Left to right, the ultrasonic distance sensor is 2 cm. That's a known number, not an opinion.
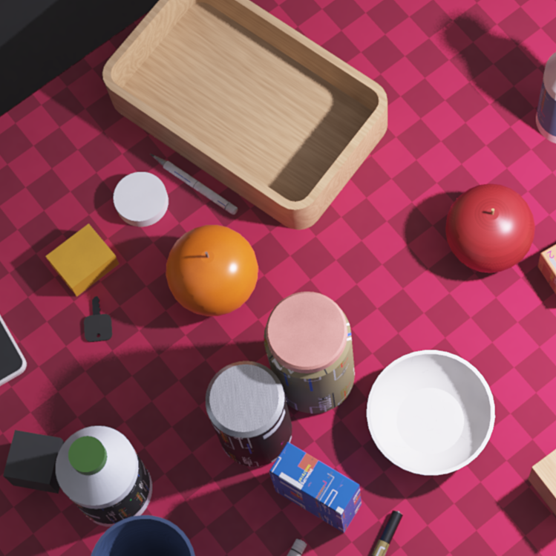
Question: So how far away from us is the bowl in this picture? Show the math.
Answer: Physical size ≈ 11.2 cm
Edge pixels: (367, 412), (494, 412)
Apparent size = 494 − 367 = 127 px
Focal length ≈ 1680 px
Distance = focal length × physical size ÷ apparent size = 1680 × 11.2 ÷ 127 = 148.2 cm
